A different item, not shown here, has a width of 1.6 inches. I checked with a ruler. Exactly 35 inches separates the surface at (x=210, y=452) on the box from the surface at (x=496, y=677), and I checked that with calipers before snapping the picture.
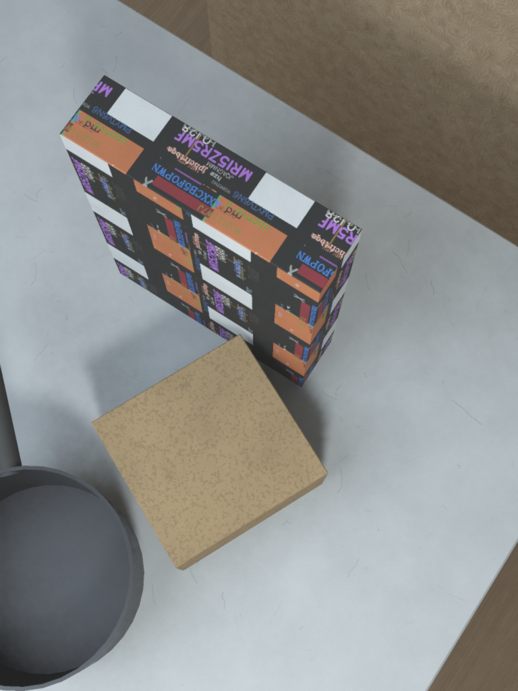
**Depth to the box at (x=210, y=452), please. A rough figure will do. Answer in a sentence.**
That's 28 inches.

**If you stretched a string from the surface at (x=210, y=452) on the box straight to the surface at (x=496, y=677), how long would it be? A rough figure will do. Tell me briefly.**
Straight line: 35 inches.

